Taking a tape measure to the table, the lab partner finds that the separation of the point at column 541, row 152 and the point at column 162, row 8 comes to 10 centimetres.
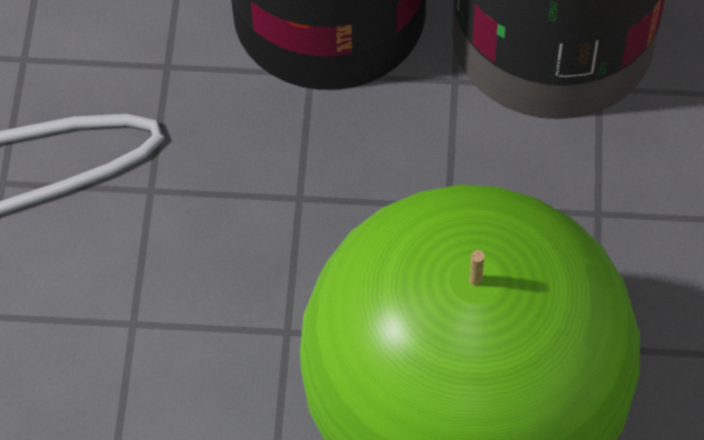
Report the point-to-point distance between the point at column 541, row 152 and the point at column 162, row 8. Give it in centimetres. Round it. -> 10 centimetres
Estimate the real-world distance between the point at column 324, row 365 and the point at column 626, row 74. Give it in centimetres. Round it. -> 12 centimetres
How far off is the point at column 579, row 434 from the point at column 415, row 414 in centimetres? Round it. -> 3 centimetres
